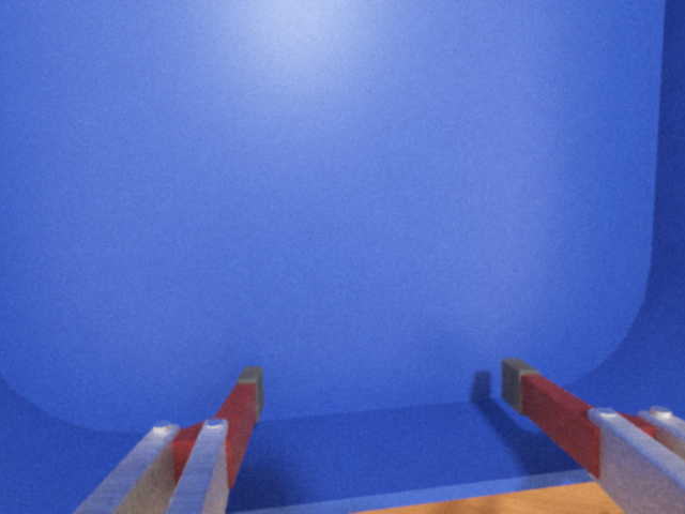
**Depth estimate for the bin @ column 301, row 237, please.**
I'd say 16.9 centimeters.

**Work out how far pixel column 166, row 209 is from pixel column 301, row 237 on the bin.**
My estimate is 5.5 centimeters.

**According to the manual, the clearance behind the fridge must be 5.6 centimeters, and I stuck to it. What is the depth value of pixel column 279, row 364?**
Roughly 17.3 centimeters from the viewpoint.

